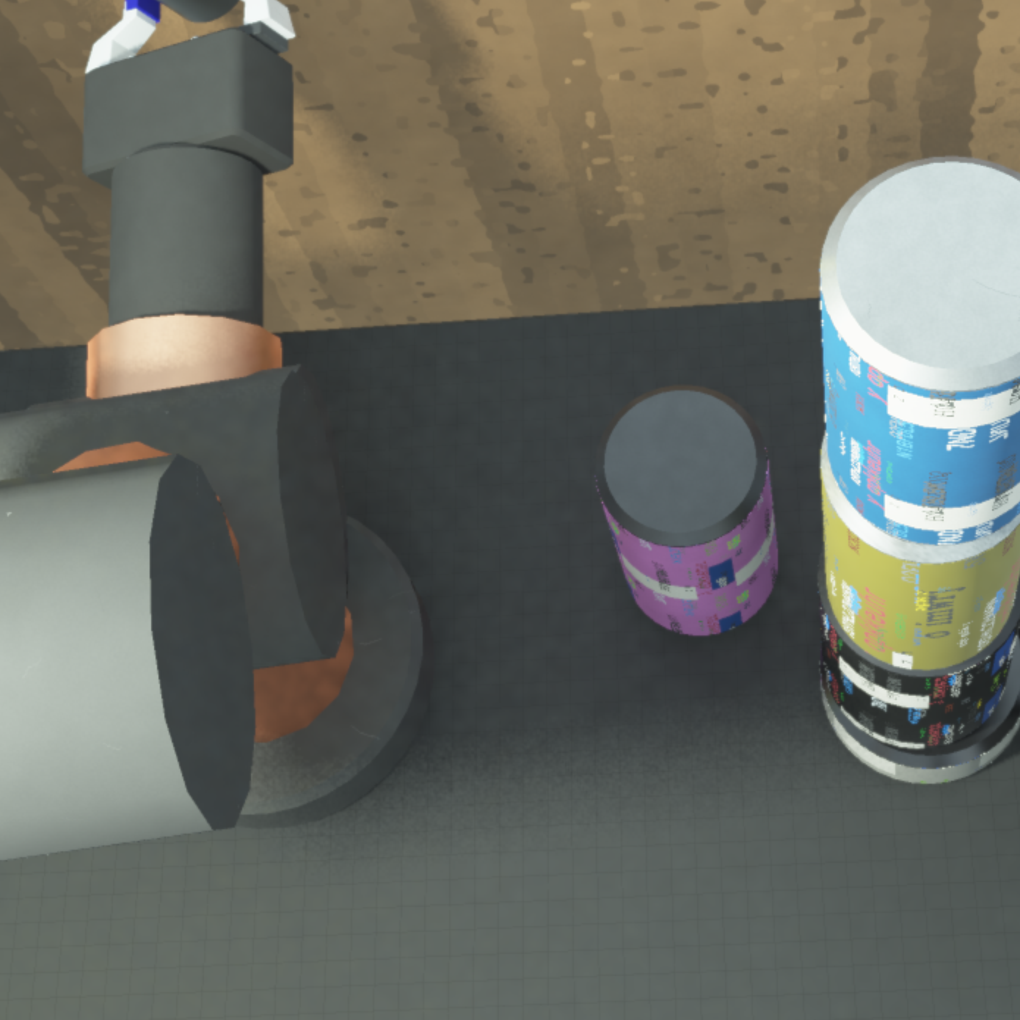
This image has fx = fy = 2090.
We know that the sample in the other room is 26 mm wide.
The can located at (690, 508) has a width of 62 mm.
